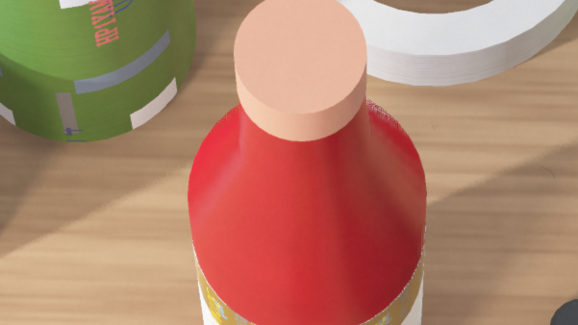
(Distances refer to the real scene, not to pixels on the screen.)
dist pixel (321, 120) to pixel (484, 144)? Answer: 24 cm
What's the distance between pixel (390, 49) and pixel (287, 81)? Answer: 23 cm
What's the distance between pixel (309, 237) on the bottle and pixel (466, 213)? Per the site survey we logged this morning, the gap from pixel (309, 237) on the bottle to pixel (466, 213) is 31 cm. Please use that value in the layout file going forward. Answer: 31 cm
